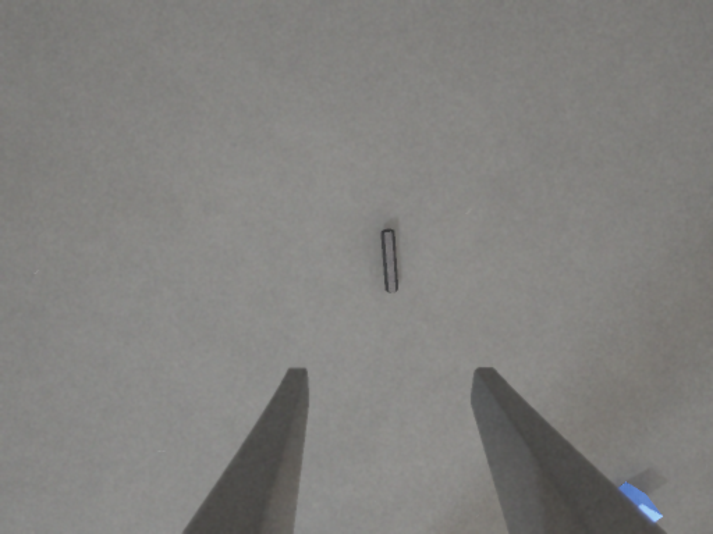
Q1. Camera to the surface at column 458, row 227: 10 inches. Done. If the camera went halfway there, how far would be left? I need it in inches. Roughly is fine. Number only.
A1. 5

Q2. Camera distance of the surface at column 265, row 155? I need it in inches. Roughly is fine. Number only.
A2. 9

